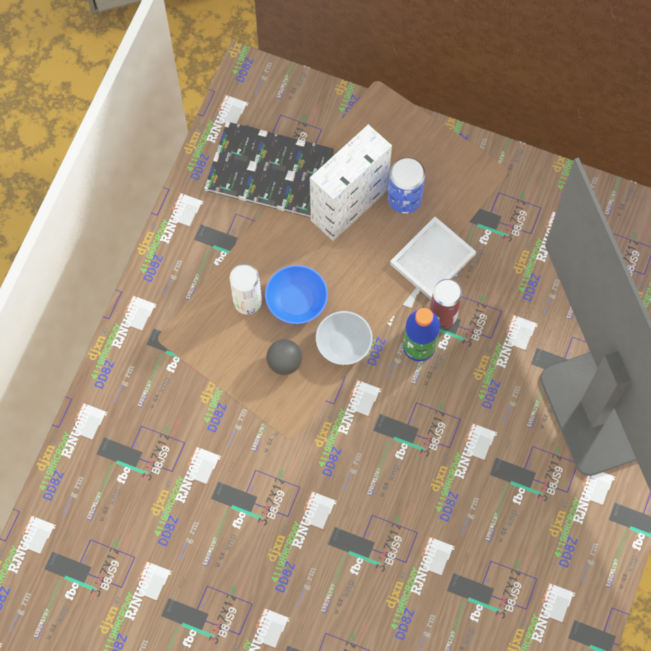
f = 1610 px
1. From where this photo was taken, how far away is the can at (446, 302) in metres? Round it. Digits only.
2.9
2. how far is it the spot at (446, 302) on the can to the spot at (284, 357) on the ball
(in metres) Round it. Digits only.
0.3
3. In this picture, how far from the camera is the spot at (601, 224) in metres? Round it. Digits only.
2.6
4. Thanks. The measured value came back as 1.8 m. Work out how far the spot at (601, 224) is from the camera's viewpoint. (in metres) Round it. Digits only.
1.8
